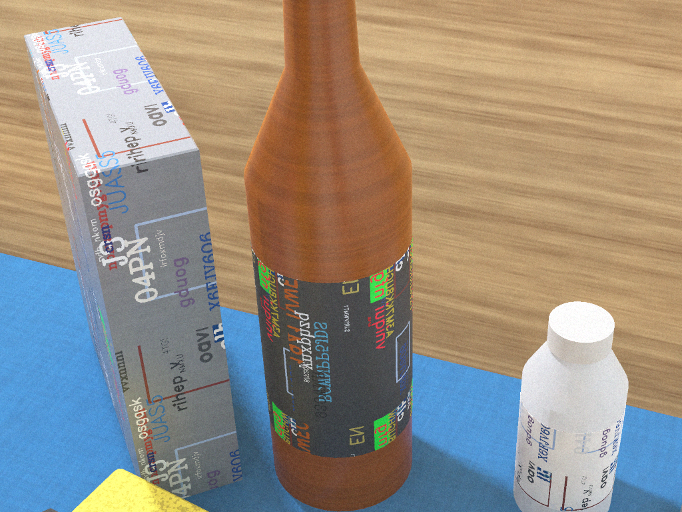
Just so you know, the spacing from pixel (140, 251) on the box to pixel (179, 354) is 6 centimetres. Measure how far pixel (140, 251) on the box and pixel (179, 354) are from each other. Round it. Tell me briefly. 6 centimetres
